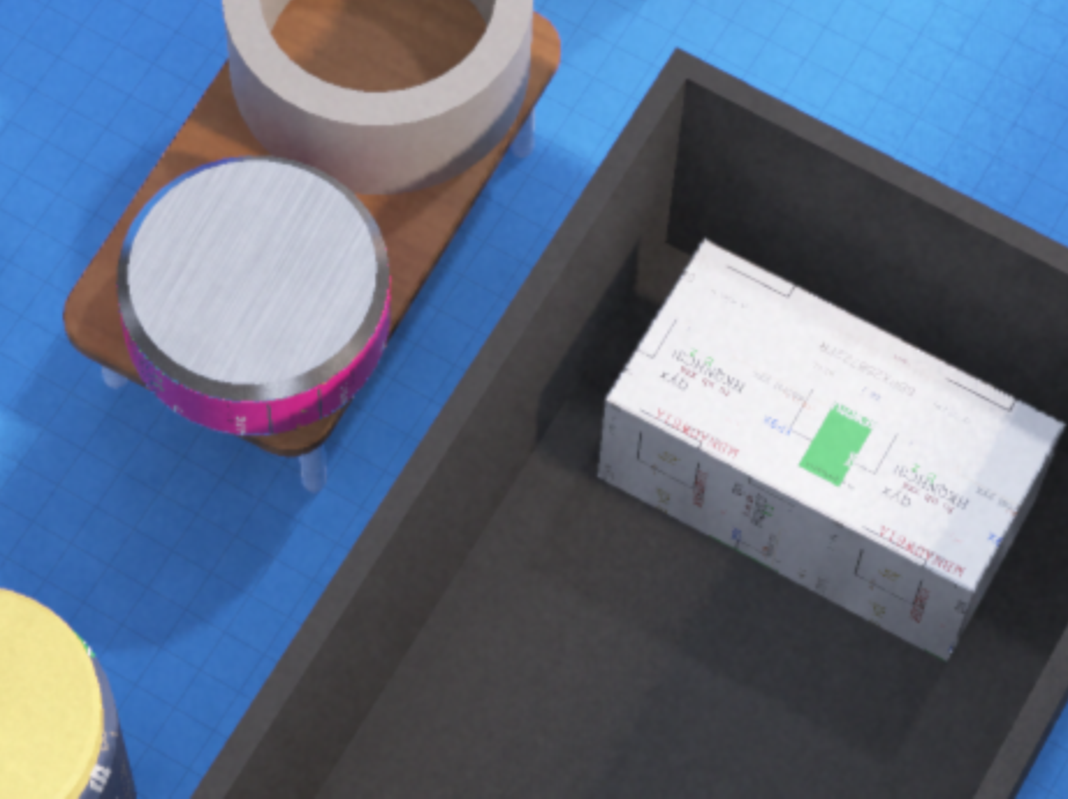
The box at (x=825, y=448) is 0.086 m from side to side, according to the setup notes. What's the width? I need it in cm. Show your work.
True size ~ 8.6 cm (given)
No estimate is needed, so the answer is 8.6 cm.
